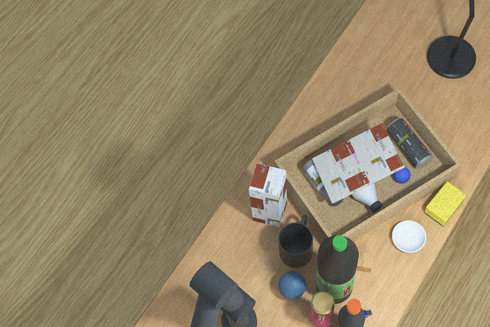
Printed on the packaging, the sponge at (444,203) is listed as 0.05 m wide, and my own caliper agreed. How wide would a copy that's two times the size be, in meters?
It works out to 0.1 m.

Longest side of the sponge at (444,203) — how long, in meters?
0.08 m.

